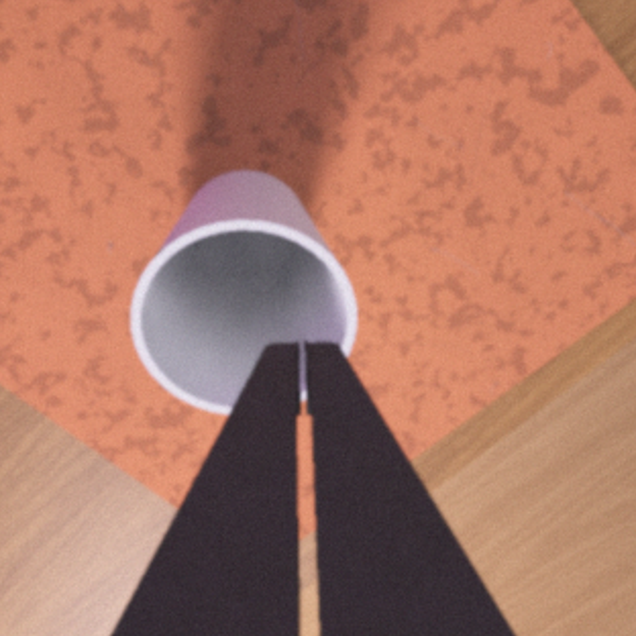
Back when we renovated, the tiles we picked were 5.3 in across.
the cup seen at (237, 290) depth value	11.8 in
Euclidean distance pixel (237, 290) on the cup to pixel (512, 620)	51.2 in
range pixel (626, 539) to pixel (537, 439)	11.8 in
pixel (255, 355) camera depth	10.5 in
